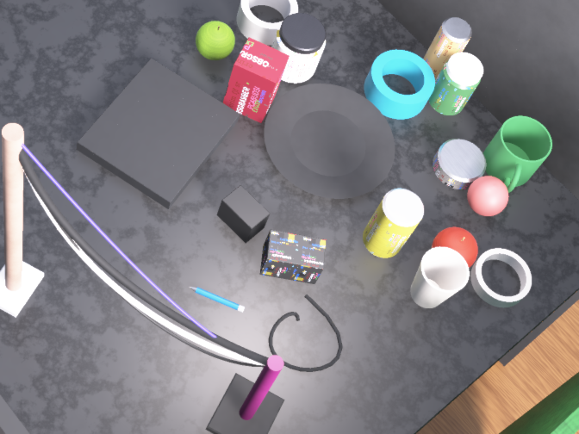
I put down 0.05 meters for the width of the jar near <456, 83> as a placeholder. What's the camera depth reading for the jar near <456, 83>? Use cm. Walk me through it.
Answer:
True size: about 6.4 cm
Edges: (439, 73), (472, 93)
Size in pixels = sqrt((472 - 439)^2 + (93 - 73)^2) = 39 px
Focal length: about 1120 px
Distance from the camera = focal length * true size / size in pixels = 1120 * 6.4 / 39 = 183.8 cm
